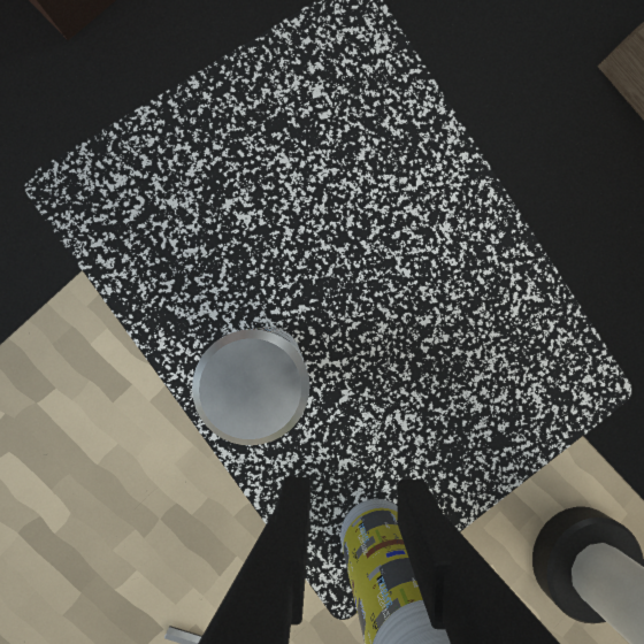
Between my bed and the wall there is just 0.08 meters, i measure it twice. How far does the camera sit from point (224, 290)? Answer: Estimated at 0.29 meters.
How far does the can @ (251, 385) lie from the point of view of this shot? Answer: Maybe 0.15 meters.
